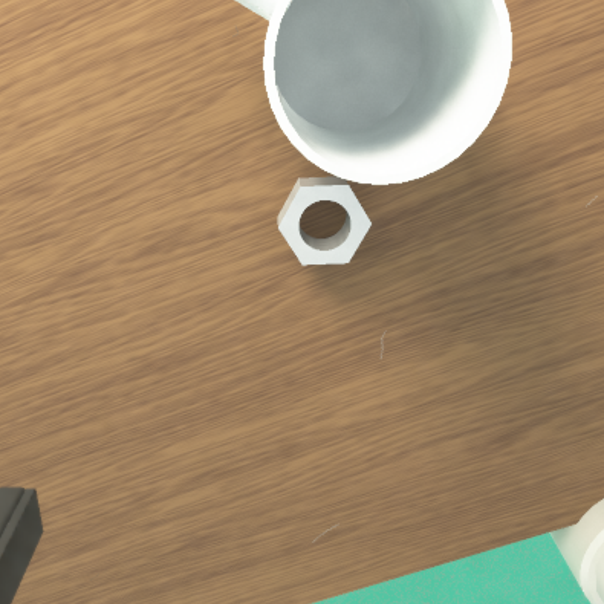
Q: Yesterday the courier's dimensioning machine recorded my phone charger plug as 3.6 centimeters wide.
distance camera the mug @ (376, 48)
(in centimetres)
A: 29.4
